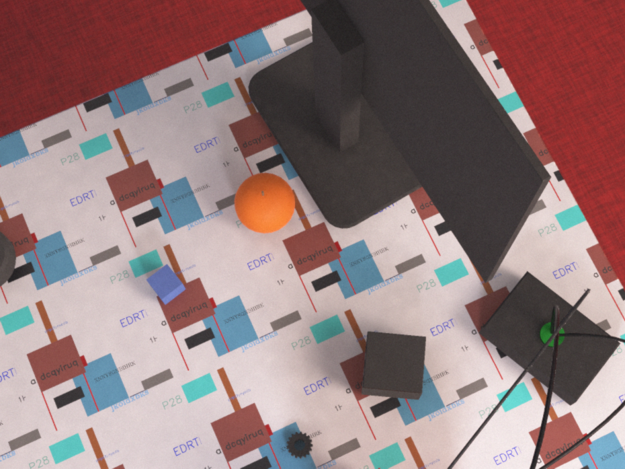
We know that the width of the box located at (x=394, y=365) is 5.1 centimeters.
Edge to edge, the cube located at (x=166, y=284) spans 2.3 centimeters.
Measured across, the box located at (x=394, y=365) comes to 5.1 centimeters.
